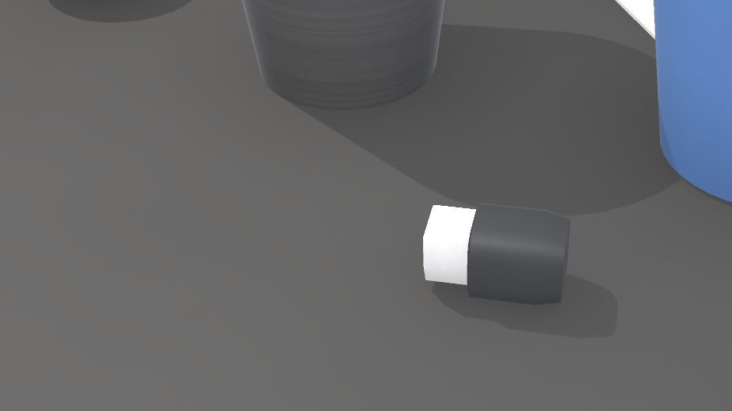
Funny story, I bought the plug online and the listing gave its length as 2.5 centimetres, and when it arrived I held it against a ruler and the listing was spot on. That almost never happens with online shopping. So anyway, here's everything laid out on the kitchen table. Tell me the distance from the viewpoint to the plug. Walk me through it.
Physical span ≈ 2.5 cm (your figure)
Opposite edges: (423, 244), (566, 260)
Span in the image = √((566 - 423)² + (260 - 244)²) = 144 px
Focal length ≈ 1260 px
Distance from the camera = focal length × physical span / span in the image = 1260 × 2.5 / 144 = 21.9 cm
